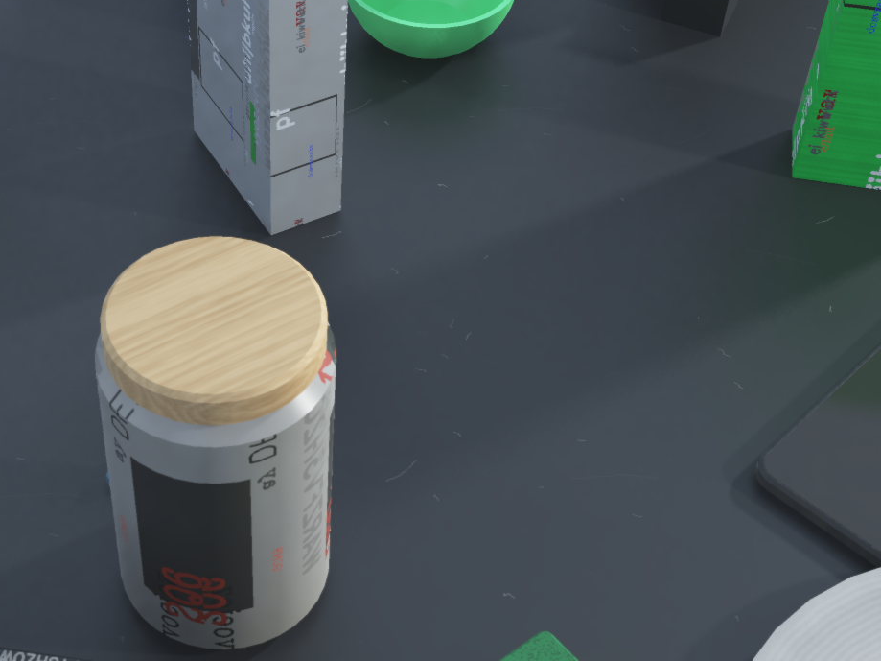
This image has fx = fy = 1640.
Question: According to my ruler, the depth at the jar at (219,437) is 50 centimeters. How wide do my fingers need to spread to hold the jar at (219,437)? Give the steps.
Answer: Distance = 50.0 cm (given)
Edges: (104, 438), (331, 446)
Size in the image = sqrt((331 - 104)**2 + (446 - 438)**2) = 227 px
True size = distance * size in the image / focal length = 50.0 * 227 / 1640 = 6.9 cm
